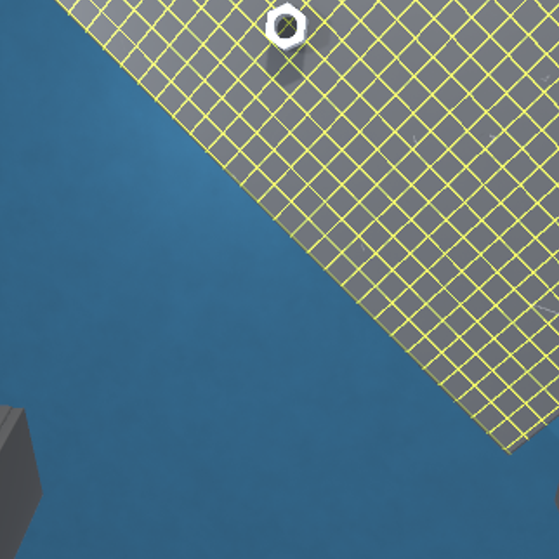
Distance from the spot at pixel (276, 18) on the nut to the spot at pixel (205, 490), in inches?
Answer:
about 50.3 inches
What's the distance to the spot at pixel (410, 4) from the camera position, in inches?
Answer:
about 13.8 inches
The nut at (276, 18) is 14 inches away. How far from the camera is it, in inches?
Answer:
14 inches
